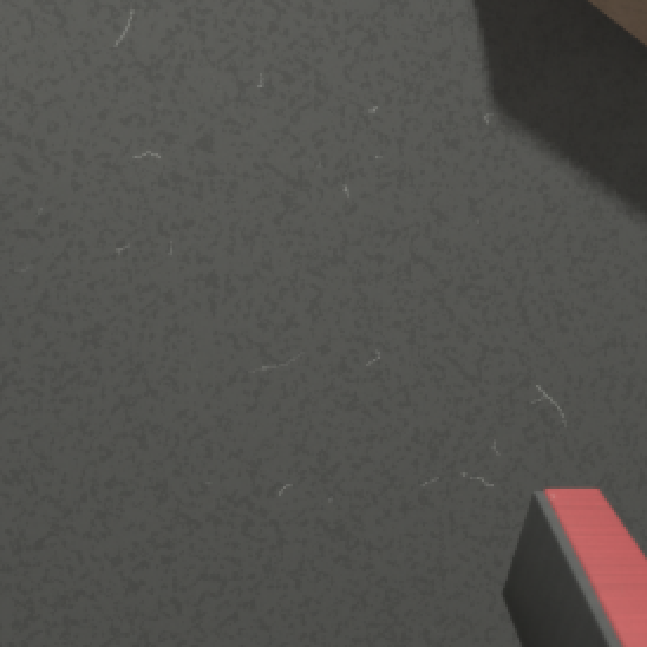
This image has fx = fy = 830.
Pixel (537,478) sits 196 millimetres from the camera.
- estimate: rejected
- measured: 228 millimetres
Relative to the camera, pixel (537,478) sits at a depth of 228 millimetres.
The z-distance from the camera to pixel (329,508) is 211 millimetres.
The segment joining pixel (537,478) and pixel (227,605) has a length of 88 millimetres.
